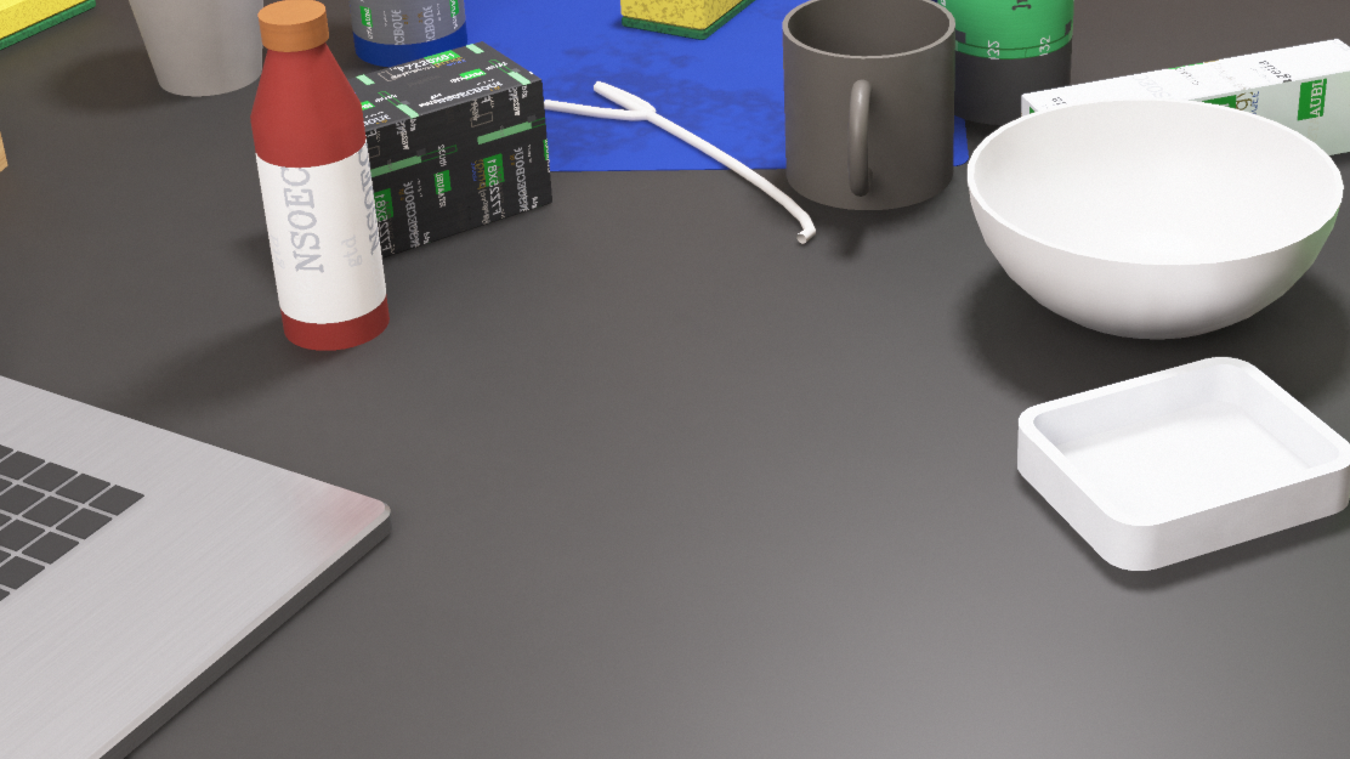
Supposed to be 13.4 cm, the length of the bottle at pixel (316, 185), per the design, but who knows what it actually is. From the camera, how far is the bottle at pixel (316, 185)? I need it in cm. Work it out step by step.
Physical size ≈ 16.7 cm
Edges: (288, 1), (342, 349)
Apparent size = √((342 − 288)² + (349 − 1)²) = 352 px
Focal length ≈ 2260 px
Depth = focal length × physical size / apparent size = 2260 × 16.7 / 352 = 107.2 cm
